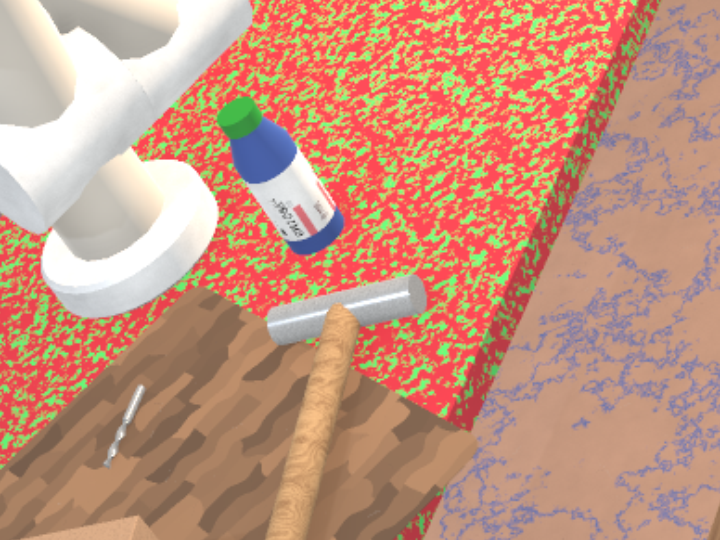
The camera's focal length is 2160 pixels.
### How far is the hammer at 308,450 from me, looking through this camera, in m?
1.37 meters

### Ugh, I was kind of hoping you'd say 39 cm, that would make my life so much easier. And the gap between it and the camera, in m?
1.37 meters

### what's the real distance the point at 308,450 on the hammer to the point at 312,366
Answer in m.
0.08 meters

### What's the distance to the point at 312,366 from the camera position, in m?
1.43 meters

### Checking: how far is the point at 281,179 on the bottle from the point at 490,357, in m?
0.21 meters

